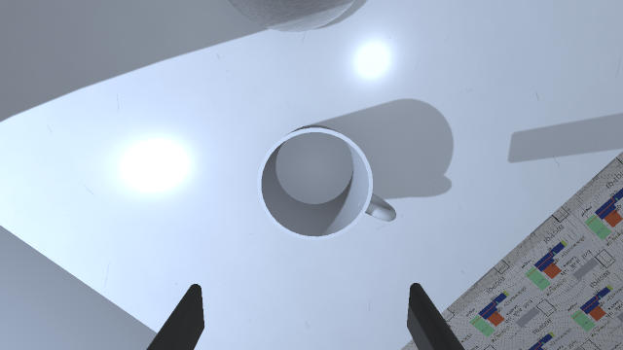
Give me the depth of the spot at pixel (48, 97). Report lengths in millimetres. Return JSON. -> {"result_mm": 269}
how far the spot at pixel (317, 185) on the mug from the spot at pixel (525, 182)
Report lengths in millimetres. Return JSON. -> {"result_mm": 218}
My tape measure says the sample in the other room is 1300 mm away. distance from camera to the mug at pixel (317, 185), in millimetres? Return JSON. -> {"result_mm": 282}
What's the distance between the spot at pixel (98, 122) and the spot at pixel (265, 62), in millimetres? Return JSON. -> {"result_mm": 179}
